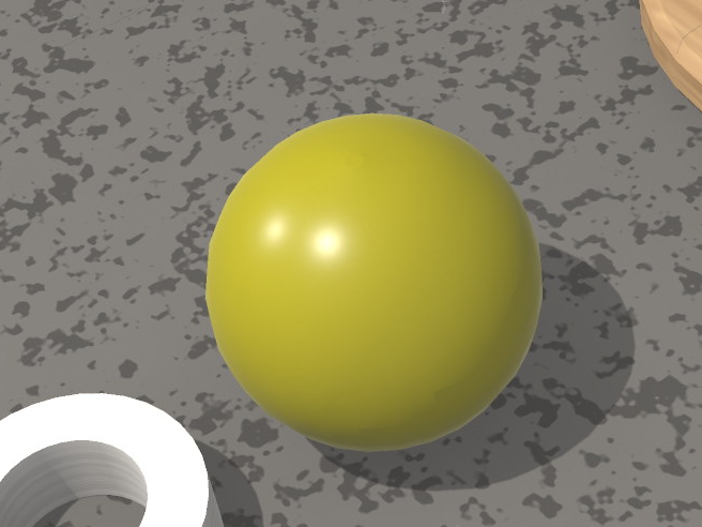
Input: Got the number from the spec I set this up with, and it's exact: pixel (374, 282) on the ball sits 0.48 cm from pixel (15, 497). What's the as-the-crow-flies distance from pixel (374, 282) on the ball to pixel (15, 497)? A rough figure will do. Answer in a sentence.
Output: I think there's been a mix-up: it looks like 9 cm, not 0.48 cm.
